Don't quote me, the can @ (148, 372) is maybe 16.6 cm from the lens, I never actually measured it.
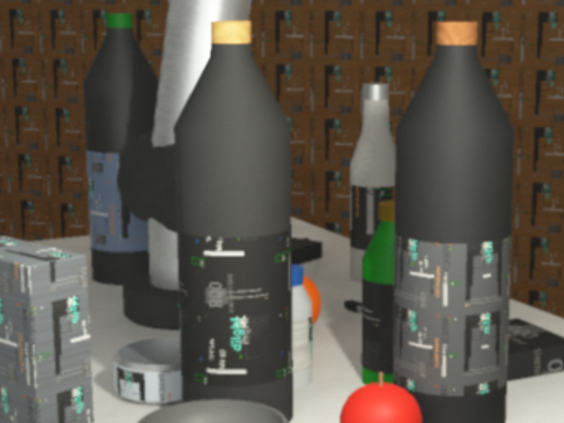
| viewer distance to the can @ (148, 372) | 93.6 cm |
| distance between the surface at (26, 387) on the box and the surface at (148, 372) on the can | 25.5 cm |
